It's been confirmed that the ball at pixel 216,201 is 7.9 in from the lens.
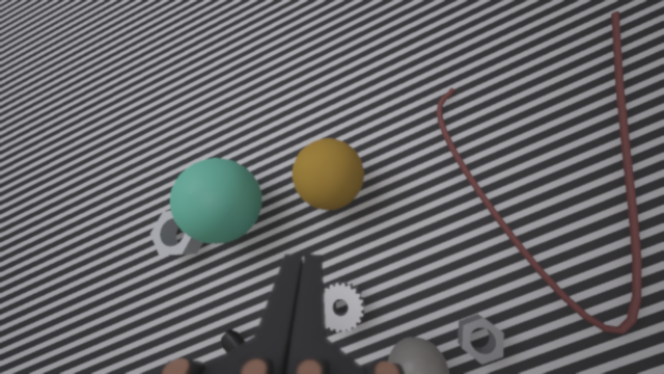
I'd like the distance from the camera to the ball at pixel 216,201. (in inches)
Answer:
7.9 in
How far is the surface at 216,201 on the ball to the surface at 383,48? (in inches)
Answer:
8.2 in
